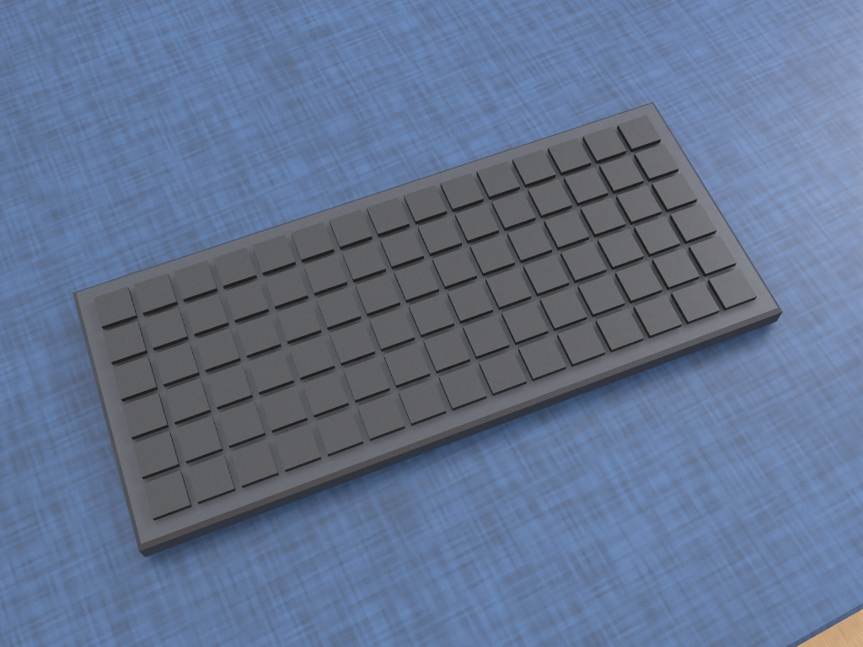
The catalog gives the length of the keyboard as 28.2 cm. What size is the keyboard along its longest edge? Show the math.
Real span = 28.2 cm (your figure)
So the length is 28.2 cm.
